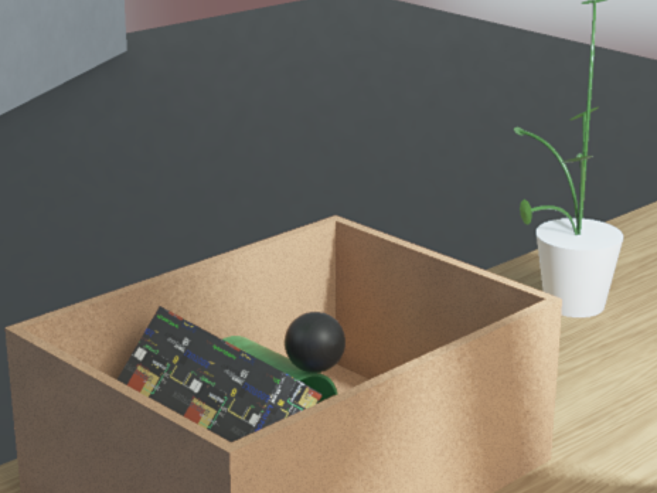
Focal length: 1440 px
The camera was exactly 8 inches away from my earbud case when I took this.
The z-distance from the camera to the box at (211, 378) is 49.2 inches.
